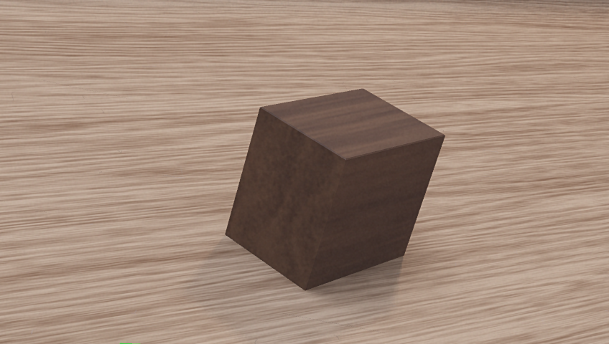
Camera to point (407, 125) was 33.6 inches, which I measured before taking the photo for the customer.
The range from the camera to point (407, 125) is 33.6 inches.
